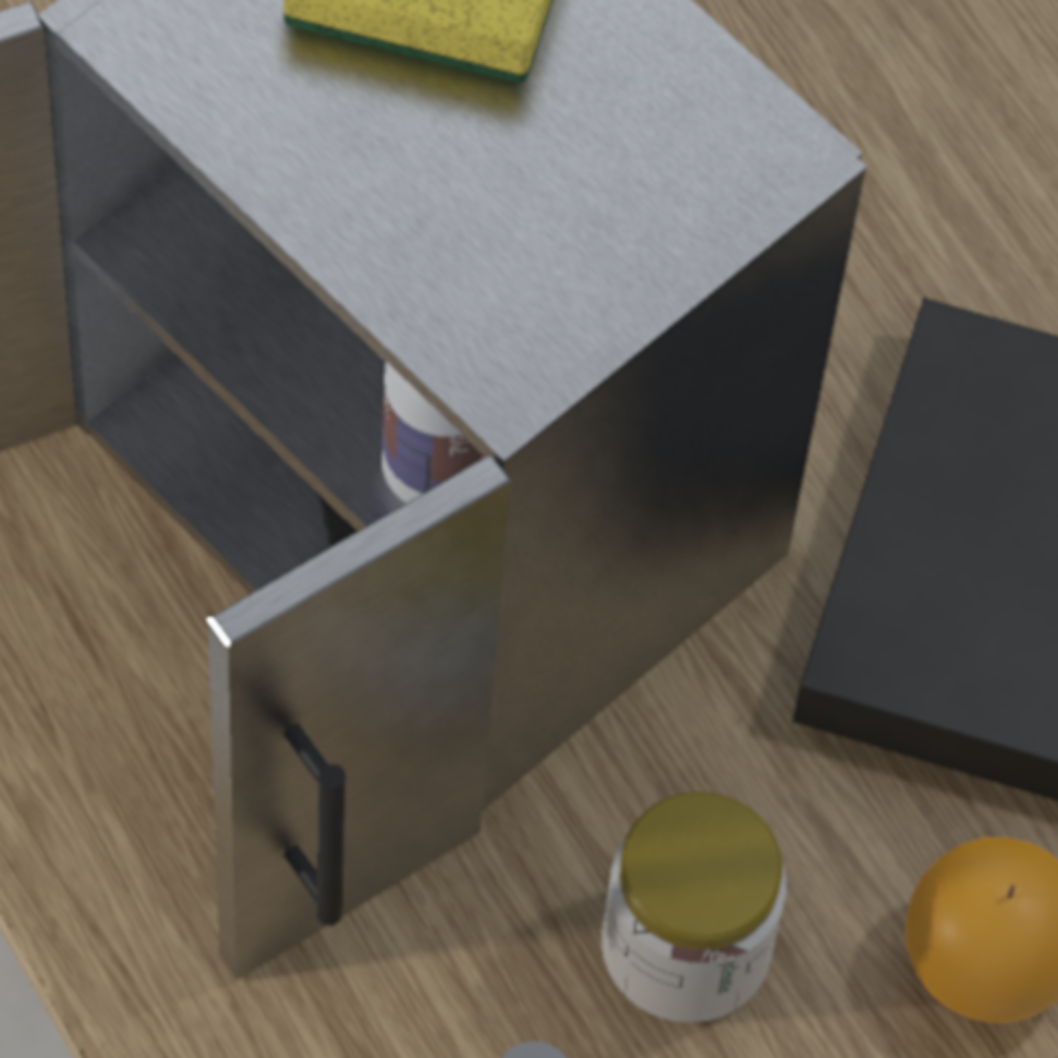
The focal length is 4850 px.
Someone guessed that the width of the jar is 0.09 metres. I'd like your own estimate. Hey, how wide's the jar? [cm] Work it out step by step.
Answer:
Depth ≈ 208.2 cm
Opposite edges: (608, 889), (777, 923)
Size in the image = √((777 - 608)² + (923 - 889)²) = 172 px
Real size = depth × size in the image / focal length = 208.2 × 172 / 4850 = 7.4 cm
